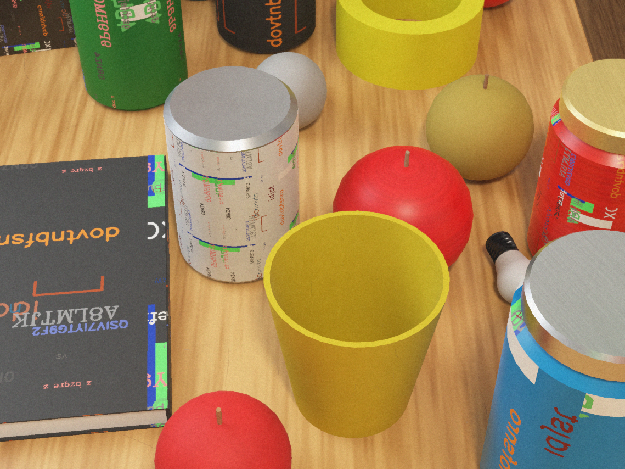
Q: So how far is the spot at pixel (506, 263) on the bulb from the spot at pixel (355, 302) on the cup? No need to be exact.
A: ~0.1 metres
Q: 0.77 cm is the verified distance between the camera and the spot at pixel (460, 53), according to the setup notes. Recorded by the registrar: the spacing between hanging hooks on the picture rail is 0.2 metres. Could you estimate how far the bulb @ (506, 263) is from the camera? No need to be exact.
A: ~0.63 metres
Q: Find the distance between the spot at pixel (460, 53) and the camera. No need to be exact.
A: About 0.77 metres, going by the photo. Is 0.77 cm a typo?
